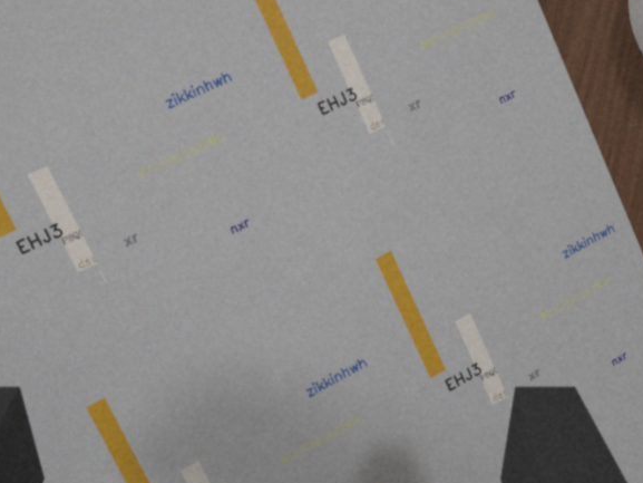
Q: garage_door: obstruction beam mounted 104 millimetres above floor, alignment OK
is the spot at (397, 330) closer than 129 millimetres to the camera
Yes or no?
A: no
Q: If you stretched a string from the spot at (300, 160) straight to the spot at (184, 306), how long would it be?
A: Taking depth into account, the spot at (300, 160) and the spot at (184, 306) are 37 millimetres apart.
